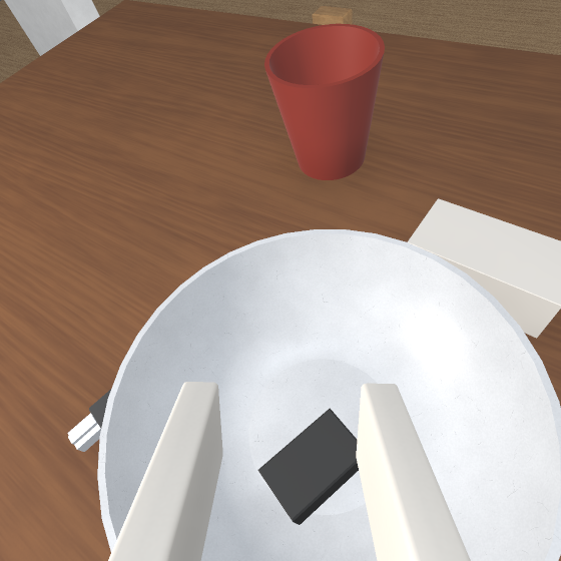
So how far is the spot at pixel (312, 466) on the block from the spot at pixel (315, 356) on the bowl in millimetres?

63 millimeters

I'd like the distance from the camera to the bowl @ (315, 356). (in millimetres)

217 millimeters

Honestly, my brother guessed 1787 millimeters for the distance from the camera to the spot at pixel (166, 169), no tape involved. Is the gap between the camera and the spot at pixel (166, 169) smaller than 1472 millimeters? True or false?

true

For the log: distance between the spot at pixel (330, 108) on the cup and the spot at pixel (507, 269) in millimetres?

133 millimeters

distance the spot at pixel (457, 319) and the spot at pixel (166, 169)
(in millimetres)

256 millimeters

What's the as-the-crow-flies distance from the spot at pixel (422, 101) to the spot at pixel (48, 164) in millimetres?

333 millimeters

